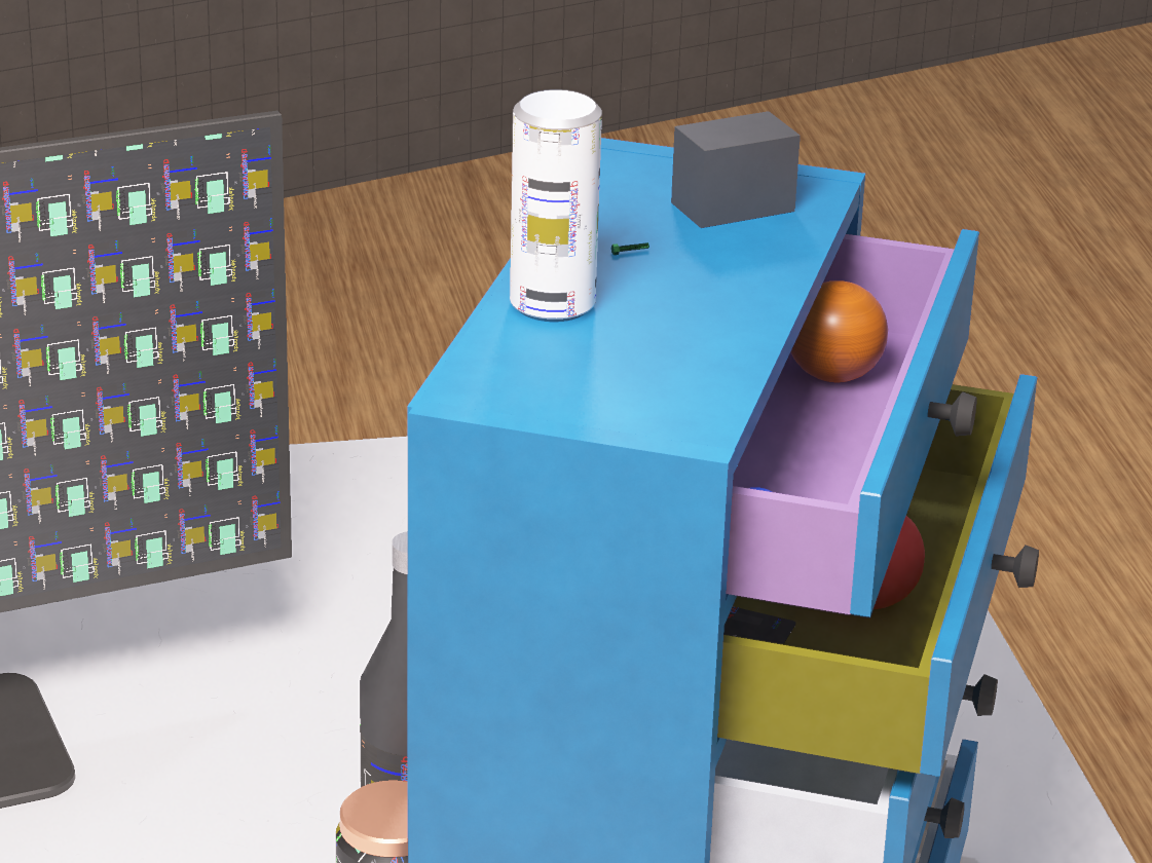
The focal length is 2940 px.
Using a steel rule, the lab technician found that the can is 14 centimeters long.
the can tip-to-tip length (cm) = 14
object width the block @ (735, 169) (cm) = 8
